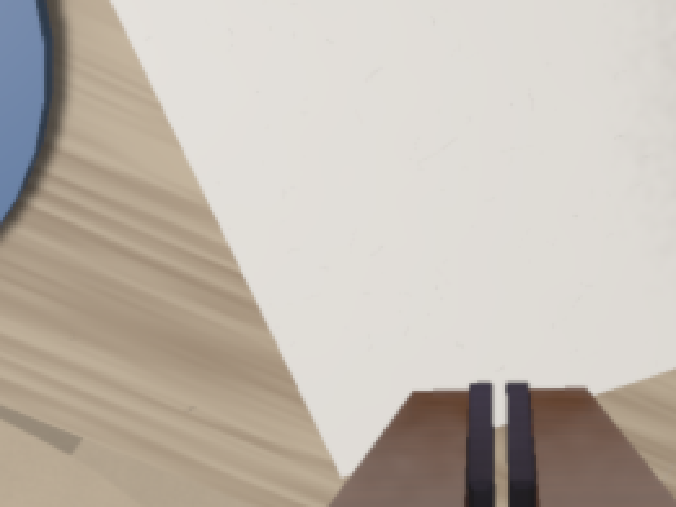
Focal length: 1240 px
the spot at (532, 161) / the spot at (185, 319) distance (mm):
60
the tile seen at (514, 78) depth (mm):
170
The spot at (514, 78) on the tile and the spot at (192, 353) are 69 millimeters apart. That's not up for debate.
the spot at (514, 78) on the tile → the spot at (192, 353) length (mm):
69
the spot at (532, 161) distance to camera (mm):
179
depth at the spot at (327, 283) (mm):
190
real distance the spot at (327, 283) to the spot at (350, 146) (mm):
22
